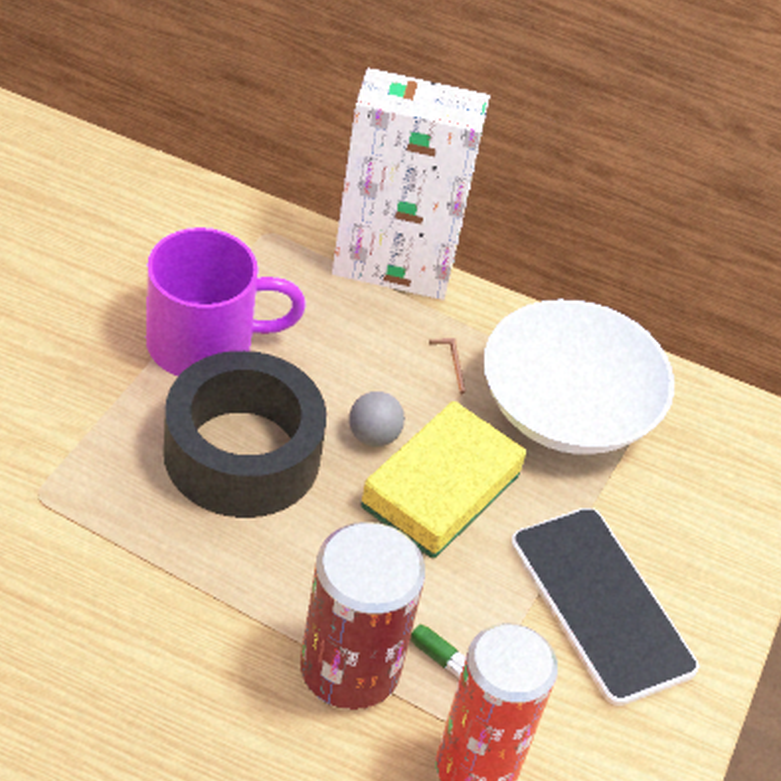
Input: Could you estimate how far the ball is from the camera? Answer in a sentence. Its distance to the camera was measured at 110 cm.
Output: That's 110 cm.
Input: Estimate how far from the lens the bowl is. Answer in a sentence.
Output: The camera is 117.6 cm from the bowl.
